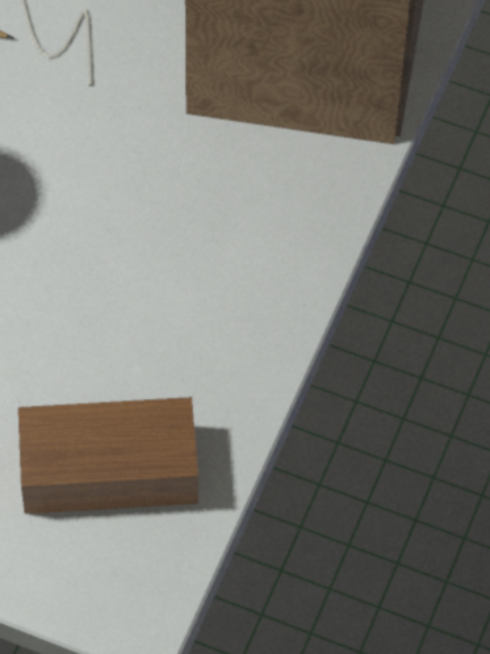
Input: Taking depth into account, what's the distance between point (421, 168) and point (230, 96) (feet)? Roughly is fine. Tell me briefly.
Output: About 3 feet apart.
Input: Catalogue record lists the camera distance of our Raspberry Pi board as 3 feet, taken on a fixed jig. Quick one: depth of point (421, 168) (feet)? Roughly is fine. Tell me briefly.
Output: Close to 10 feet.
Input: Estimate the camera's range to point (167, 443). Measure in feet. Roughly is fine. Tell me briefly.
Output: 6 feet.
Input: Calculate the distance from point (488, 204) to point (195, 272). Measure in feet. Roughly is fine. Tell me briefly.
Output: Roughly 4 feet in a straight line.
